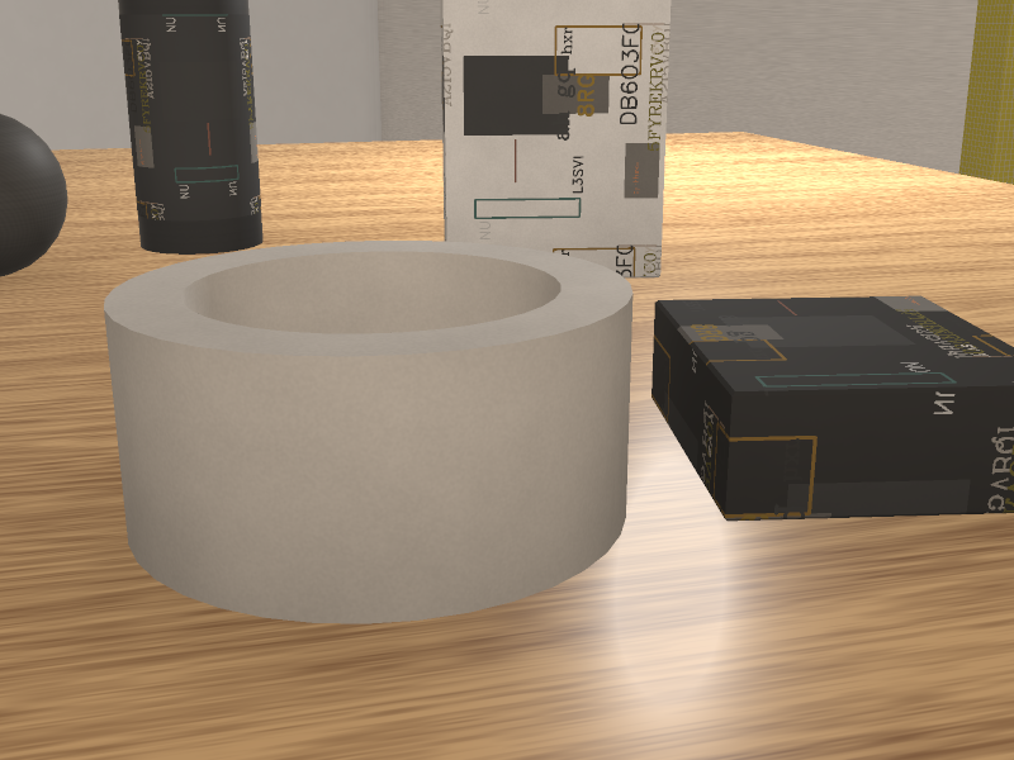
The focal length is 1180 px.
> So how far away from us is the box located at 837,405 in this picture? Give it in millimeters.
238
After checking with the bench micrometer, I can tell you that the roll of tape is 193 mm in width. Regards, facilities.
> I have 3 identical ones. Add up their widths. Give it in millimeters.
579
